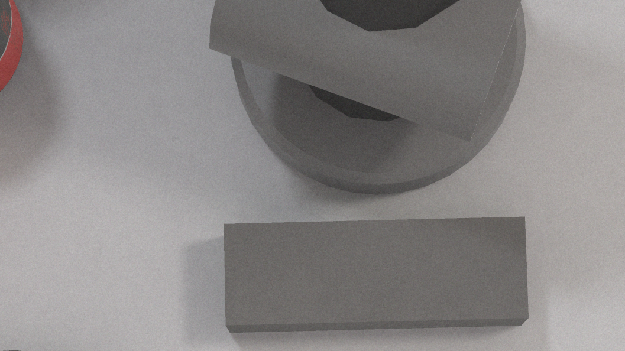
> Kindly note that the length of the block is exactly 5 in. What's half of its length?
2.5 in
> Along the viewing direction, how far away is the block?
34.5 in
